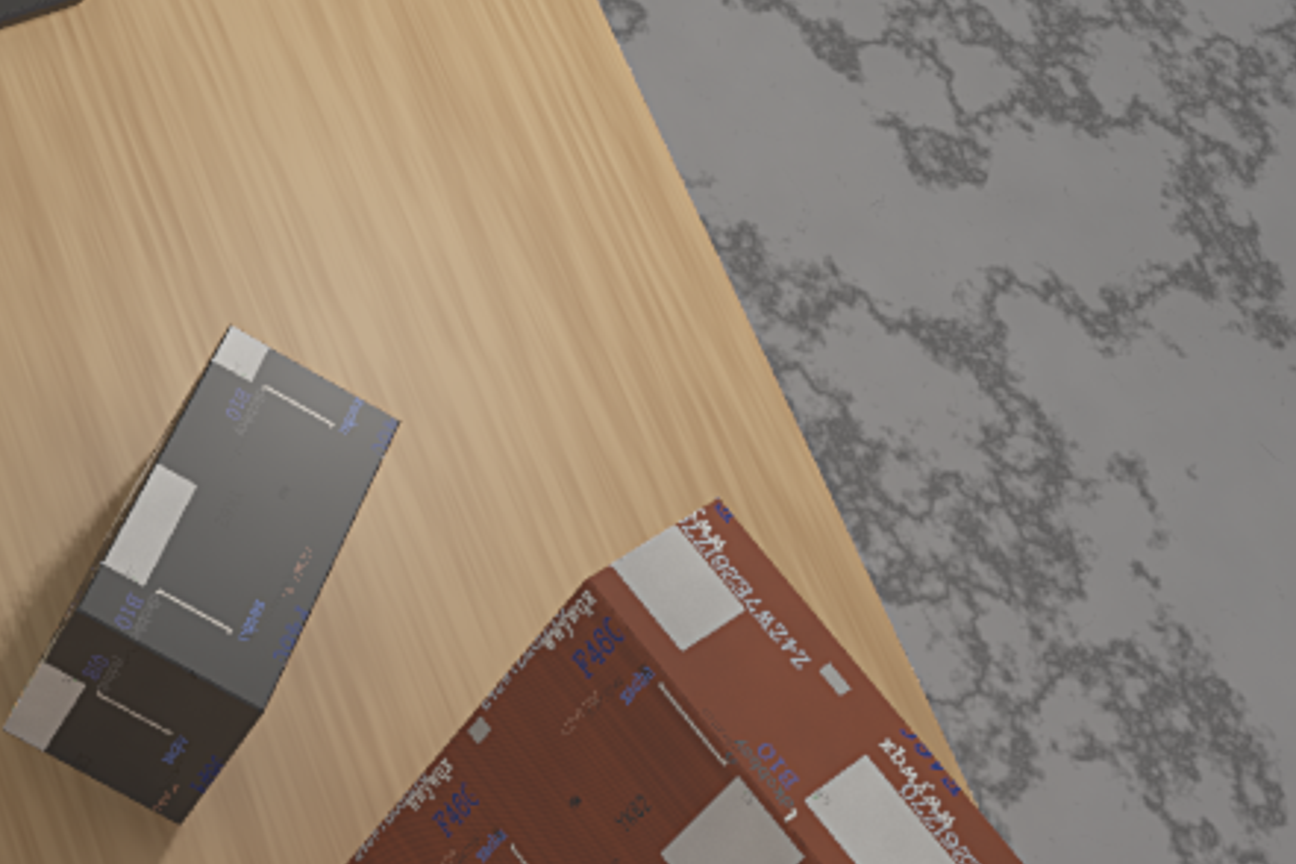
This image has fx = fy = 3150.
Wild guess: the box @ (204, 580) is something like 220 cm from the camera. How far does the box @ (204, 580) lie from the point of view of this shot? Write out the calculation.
True size ≈ 14.6 cm
Edge pixels: (100, 779), (319, 376)
Size in pixels = √((319 - 100)² + (779 - 376)²) = 459 px
Distance = focal length · true size / size in pixels = 3150 · 14.6 / 459 = 100.2 cm
